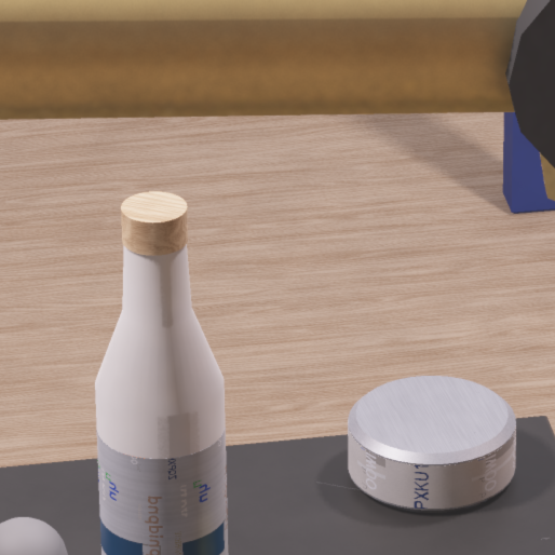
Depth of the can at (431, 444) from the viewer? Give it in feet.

7.6

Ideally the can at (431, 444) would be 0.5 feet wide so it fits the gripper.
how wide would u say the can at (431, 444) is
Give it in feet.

0.3

